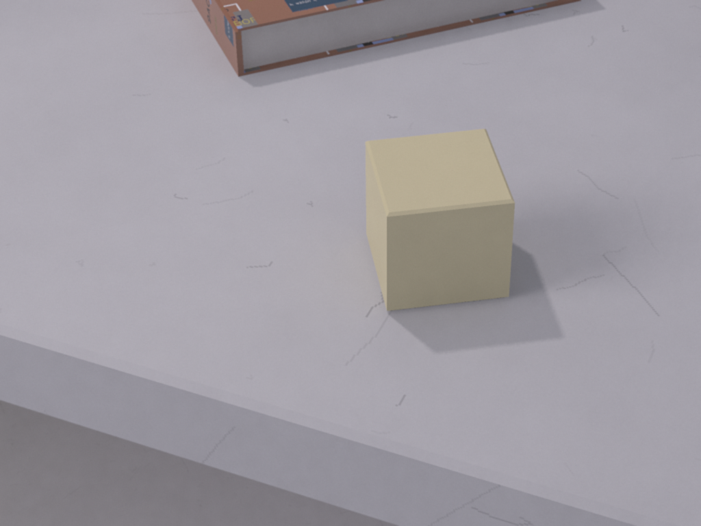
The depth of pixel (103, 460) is 149.3 cm.
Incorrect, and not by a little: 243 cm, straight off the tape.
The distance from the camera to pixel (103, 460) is 243 cm.
